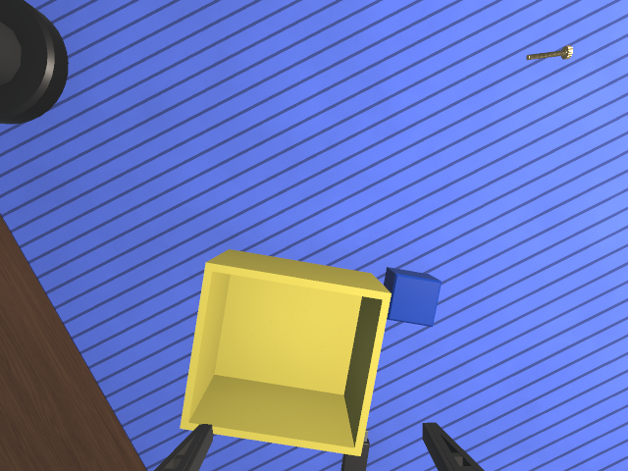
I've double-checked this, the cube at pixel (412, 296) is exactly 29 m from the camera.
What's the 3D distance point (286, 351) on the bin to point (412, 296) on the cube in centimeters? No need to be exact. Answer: Approximately 11 centimeters.
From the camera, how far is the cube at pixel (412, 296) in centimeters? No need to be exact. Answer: That 29 m doesn't fit this picture. I'd estimate 29 centimeters.
